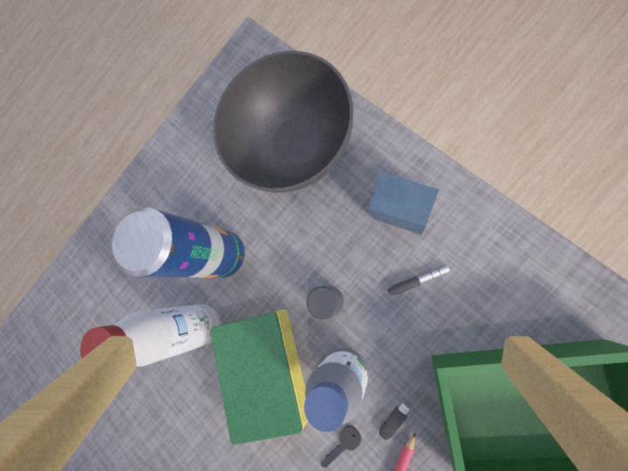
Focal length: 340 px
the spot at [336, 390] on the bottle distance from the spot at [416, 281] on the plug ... 133 mm
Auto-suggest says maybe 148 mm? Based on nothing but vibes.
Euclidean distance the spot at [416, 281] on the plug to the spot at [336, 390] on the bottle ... 133 mm
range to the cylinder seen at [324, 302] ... 314 mm
